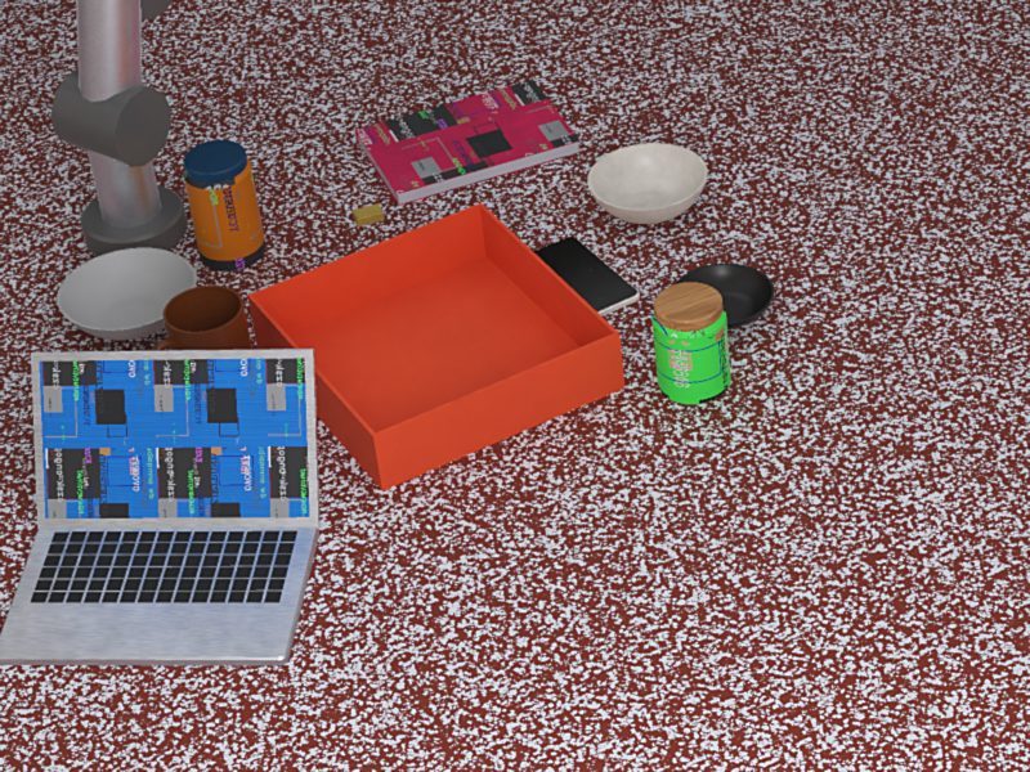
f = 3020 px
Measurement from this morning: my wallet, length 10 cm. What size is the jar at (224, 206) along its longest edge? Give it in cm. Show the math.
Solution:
Distance from the camera ~ 354.0 cm
Opposite edges: (211, 140), (237, 270)
Size in the image = sqrt((237 - 211)**2 + (270 - 140)**2) = 133 px
Actual size = distance from the camera * size in the image / focal length = 354.0 * 133 / 3020 = 15.6 cm
